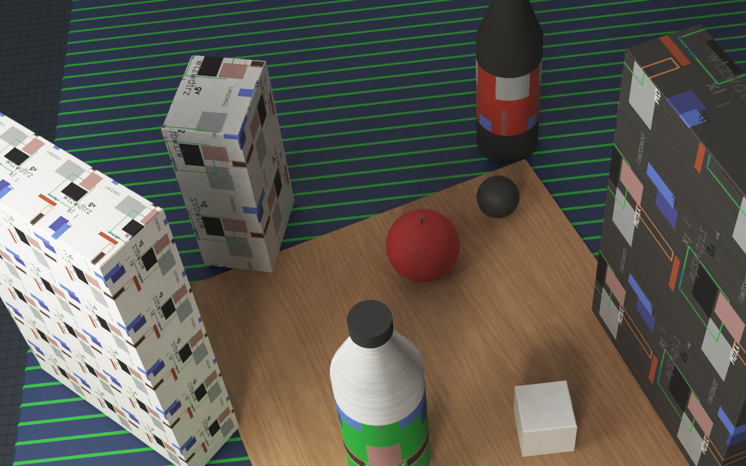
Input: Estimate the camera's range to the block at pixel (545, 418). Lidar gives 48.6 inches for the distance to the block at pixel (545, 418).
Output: 48.6 inches.
